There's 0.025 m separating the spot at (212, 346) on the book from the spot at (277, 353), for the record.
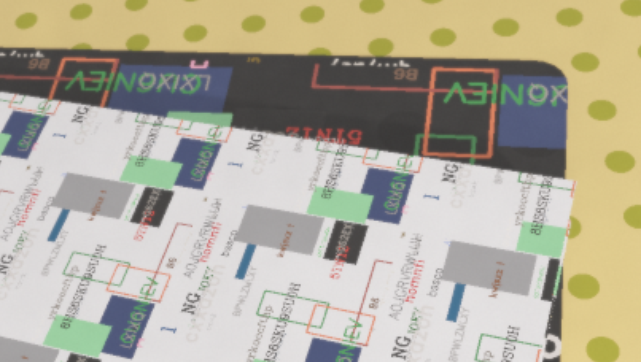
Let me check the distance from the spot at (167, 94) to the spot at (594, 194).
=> 0.199 m.
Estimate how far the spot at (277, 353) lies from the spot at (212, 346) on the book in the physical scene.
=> 0.025 m.
